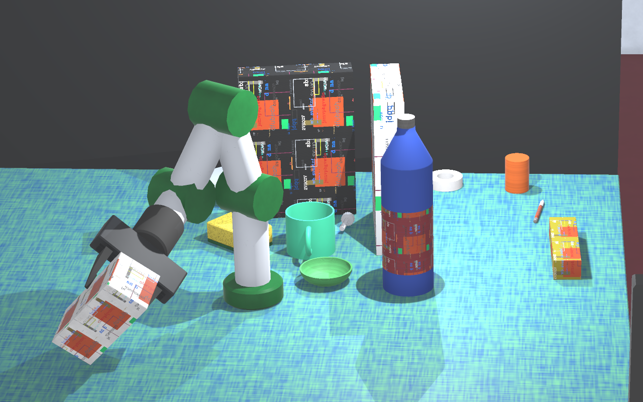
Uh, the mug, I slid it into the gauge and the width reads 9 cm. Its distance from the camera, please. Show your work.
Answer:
Actual size ≈ 9.0 cm (from the question)
Opposite edges: (285, 231), (334, 229)
Apparent size = √((334 - 285)² + (231 - 229)²) = 49 px
Focal length ≈ 2160 px
Depth = focal length × actual size / apparent size = 2160 × 9.0 / 49 = 396.7 cm
